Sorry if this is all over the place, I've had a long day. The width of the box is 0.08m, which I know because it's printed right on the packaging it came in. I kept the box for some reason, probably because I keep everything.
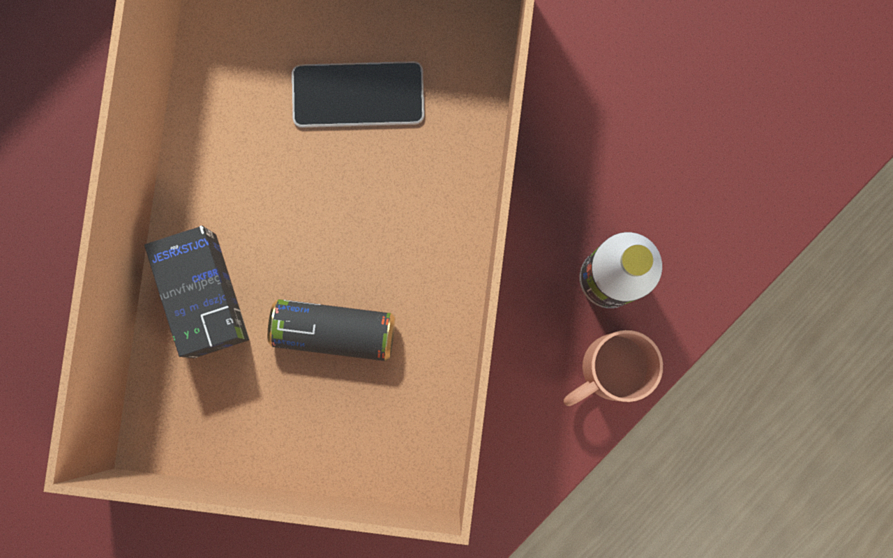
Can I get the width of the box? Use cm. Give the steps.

Actual span = 8.0 cm, as given
Answer: 8.0 cm
